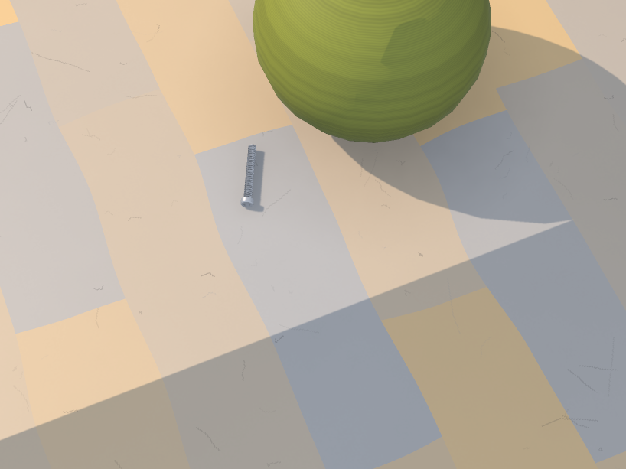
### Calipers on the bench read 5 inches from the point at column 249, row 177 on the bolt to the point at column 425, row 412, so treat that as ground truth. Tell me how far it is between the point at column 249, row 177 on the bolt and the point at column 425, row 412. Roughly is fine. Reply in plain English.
5 inches, going by the figure you gave.

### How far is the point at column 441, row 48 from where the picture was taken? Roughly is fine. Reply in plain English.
17 inches from the camera.

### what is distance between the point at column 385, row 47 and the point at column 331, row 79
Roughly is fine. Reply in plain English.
I get 1 inch.

